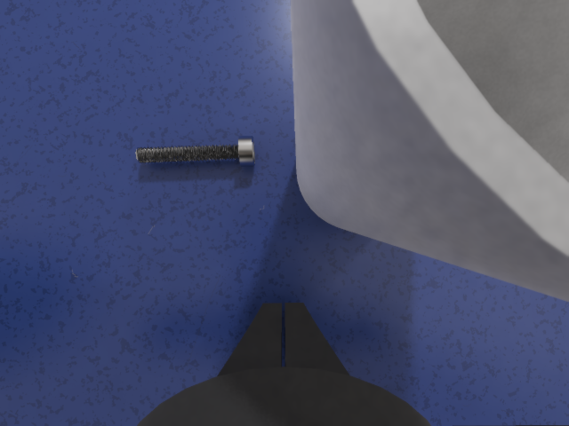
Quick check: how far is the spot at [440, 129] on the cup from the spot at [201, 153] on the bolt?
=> Approximately 104 millimetres
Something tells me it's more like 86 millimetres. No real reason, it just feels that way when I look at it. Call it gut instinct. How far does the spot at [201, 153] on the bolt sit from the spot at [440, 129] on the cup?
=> Approximately 104 millimetres
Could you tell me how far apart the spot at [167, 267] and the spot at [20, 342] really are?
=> Approximately 58 millimetres
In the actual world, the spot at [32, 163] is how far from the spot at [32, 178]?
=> Approximately 6 millimetres
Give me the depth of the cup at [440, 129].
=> Approximately 14 millimetres
